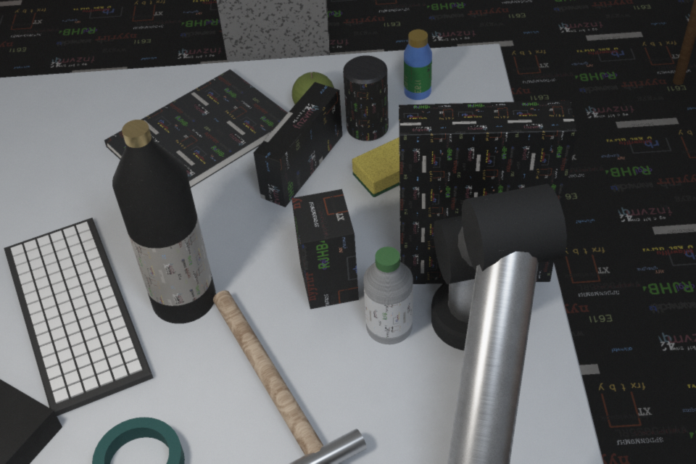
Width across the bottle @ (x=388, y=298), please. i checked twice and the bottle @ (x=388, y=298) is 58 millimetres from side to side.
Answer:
58 millimetres.
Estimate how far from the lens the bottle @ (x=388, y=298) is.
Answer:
Roughly 1168 millimetres.
